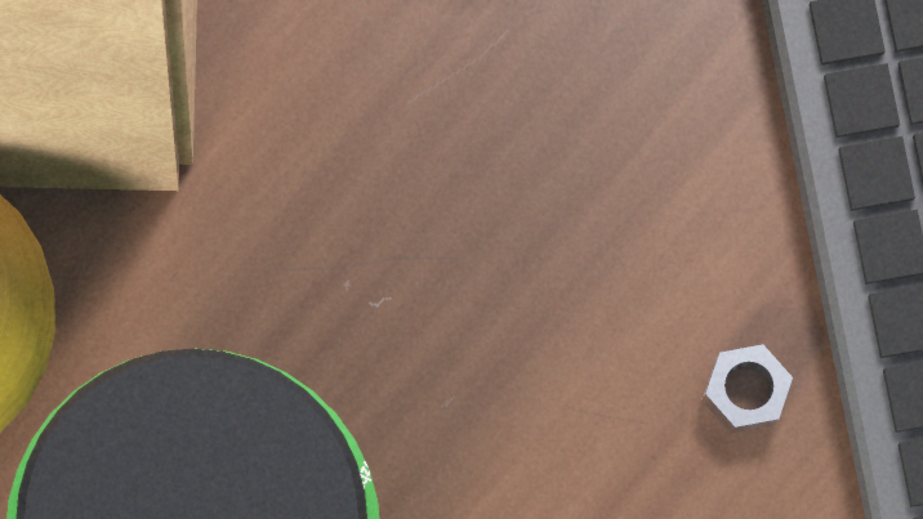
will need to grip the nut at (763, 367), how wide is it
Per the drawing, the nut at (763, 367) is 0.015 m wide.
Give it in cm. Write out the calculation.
Actual size = 1.5 cm (your figure)
There's nothing to calculate: the width is 1.5 cm.
